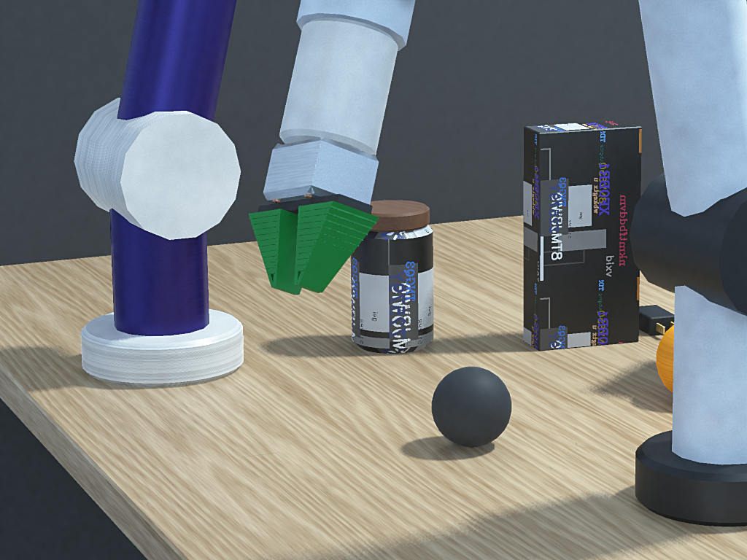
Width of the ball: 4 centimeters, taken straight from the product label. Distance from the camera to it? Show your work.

Physical size = 4.0 cm, as given
Opposite edges: (432, 406), (511, 406)
Apparent size = 511 - 432 = 79 px
Focal length ≈ 2250 px
Depth = focal length × physical size / apparent size = 2250 × 4.0 / 79 = 113.9 cm
